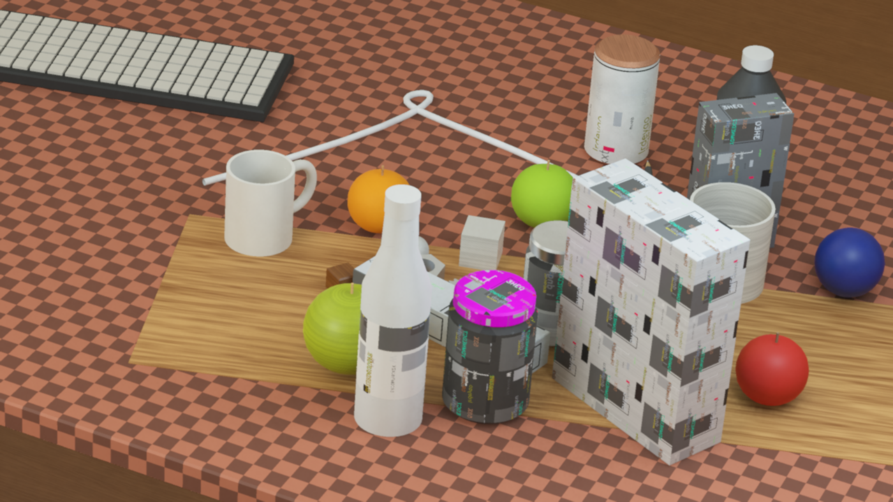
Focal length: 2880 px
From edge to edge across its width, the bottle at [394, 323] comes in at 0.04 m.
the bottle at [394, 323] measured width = 0.04 m
